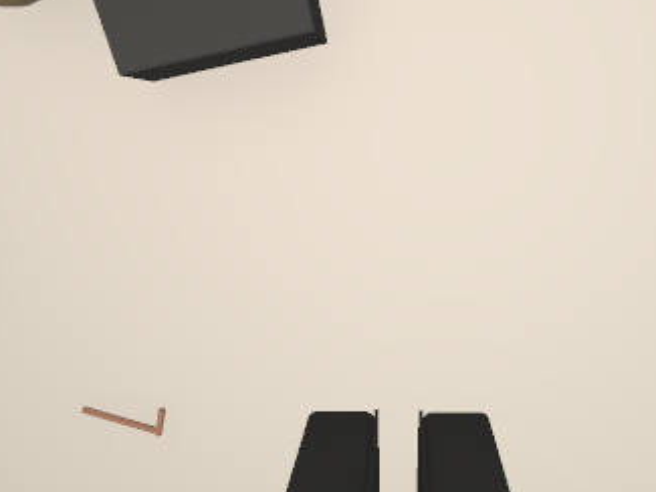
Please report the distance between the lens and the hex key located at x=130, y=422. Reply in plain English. I'd say 268 mm.
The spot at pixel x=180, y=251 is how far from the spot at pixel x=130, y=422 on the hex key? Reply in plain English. My estimate is 110 mm.
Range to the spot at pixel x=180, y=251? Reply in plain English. About 238 mm from the camera.
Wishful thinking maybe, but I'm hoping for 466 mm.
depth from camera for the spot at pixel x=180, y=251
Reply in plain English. 238 mm.
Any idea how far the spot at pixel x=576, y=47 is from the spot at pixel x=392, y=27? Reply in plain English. Approximately 75 mm.
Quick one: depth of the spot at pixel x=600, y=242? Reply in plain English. 194 mm or so.
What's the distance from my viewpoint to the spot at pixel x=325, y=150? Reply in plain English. The depth is 211 mm.
